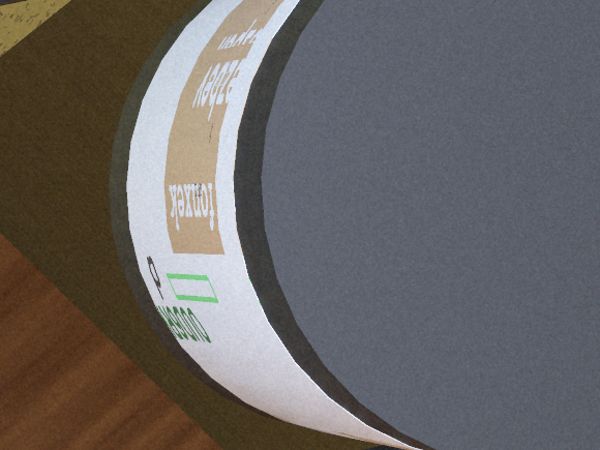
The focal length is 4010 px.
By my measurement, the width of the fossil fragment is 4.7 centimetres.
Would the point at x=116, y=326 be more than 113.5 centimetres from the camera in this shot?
yes
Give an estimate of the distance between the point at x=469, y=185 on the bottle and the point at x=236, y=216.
It comes to 2.9 centimetres.
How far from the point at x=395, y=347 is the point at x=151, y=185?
Just about 6.9 centimetres.
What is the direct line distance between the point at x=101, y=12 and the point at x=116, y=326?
About 19.7 centimetres, straight-line.
